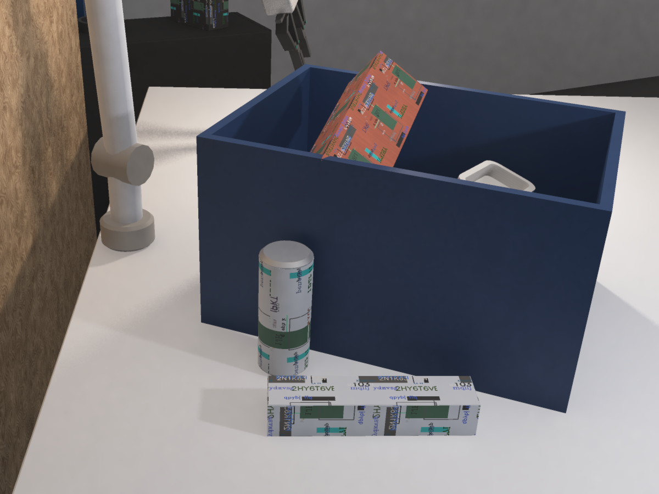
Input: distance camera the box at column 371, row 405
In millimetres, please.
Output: 762 millimeters
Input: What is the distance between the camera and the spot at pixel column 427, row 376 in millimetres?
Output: 804 millimeters
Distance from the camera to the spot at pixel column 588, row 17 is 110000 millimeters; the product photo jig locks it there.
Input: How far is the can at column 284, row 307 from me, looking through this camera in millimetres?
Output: 808 millimeters
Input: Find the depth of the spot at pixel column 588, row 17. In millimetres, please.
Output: About 4479 millimeters, going by the photo. Is 110000 millimeters a typo?
